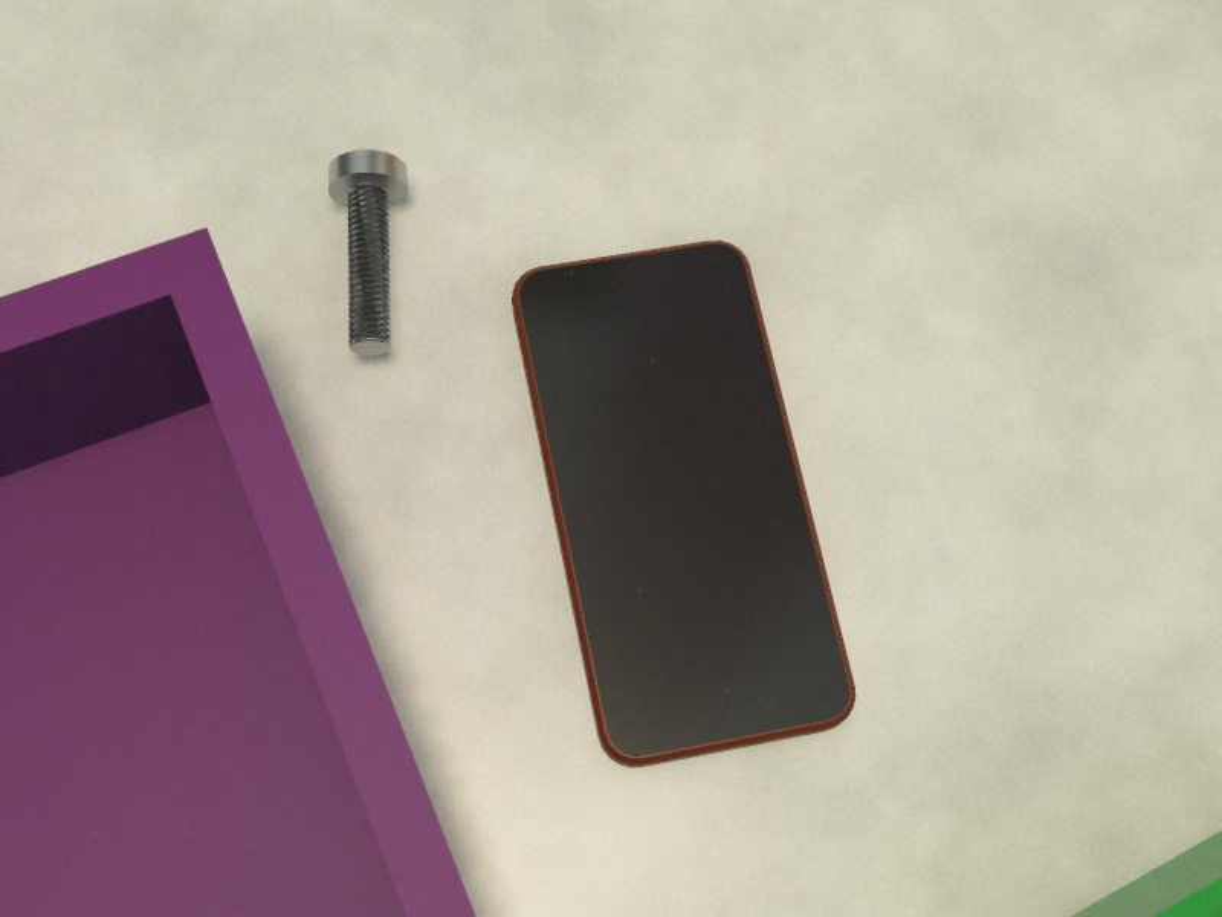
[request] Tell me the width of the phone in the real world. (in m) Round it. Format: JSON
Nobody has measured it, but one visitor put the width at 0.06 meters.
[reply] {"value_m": 0.07}
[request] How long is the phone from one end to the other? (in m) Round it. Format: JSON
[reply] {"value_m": 0.15}
